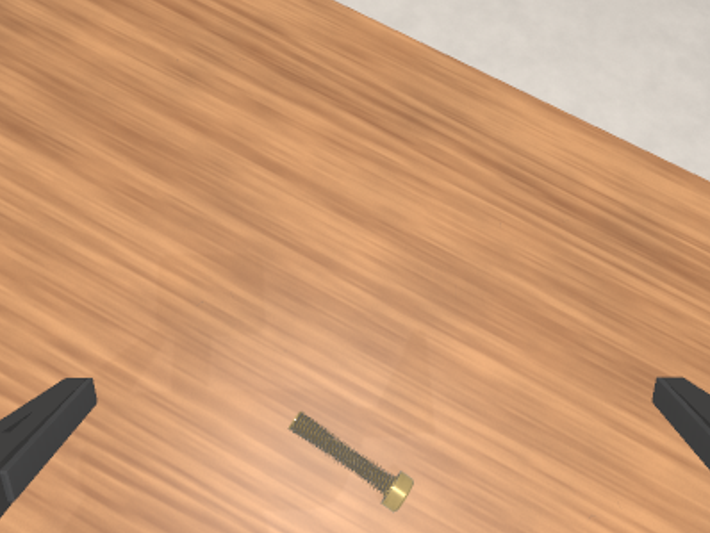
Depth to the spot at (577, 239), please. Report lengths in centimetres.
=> 29.3 centimeters, roughly.
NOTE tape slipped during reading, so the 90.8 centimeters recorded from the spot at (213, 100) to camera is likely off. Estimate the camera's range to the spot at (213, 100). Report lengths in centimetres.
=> The spot at (213, 100) sits about 31.4 centimeters away.
